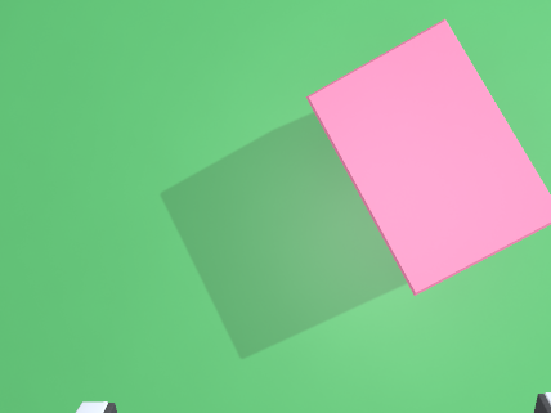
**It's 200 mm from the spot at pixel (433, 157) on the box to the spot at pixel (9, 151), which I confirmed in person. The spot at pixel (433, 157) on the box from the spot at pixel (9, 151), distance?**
200 mm

